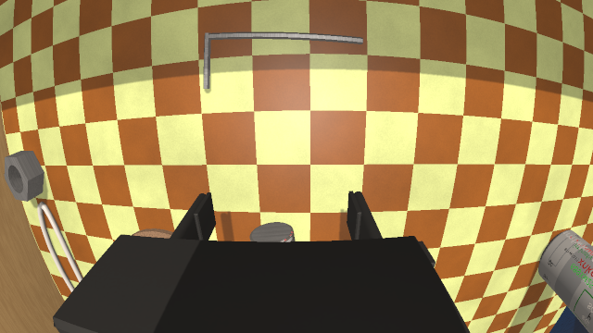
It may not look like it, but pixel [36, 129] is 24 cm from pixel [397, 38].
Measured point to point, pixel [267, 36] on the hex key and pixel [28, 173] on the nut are 18.9 cm apart.
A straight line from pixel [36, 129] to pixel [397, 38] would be 24 cm long.
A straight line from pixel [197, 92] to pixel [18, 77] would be 16 cm long.
